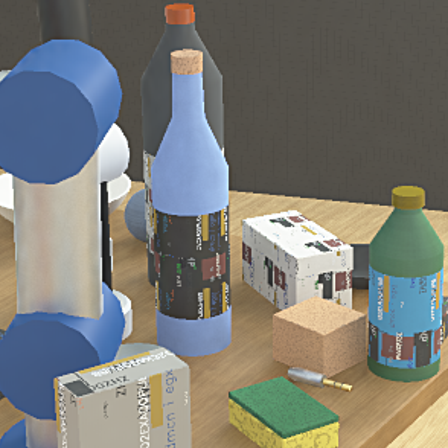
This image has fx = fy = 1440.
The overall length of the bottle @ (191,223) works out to 1 ft.
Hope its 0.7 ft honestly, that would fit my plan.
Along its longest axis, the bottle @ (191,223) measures 1 ft.
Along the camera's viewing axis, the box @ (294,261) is 4.9 ft out.
